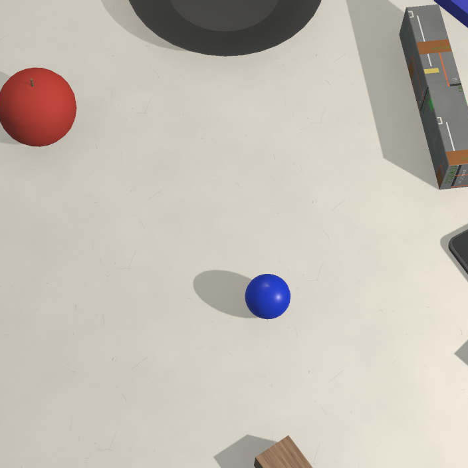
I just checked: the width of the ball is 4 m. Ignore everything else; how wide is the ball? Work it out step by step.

4 m can't be right, so I'll go by the picture.
Distance from the camera ≈ 105.4 cm
Edge pixels: (244, 296), (290, 296)
Size in pixels = 290 − 244 = 46 px
Focal length ≈ 1140 px
True size = distance from the camera × size in pixels ÷ focal length = 105.4 × 46 ÷ 1140 = 4.3 cm
